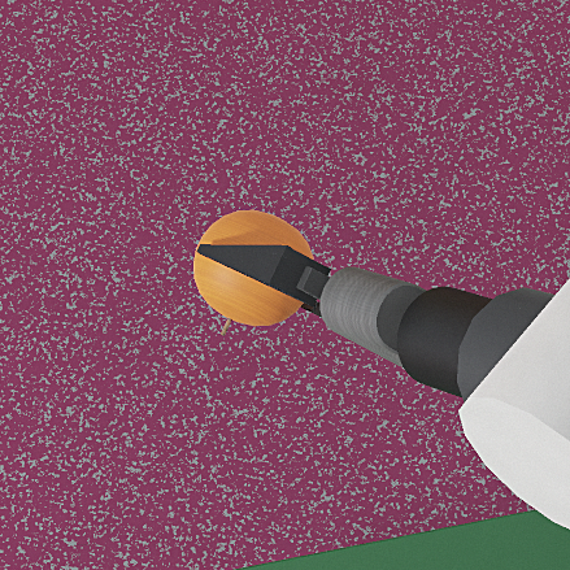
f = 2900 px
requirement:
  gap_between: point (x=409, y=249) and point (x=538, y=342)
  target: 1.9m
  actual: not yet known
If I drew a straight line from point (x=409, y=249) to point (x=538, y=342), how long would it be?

1.57m.

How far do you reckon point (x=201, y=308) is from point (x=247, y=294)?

1.27m.

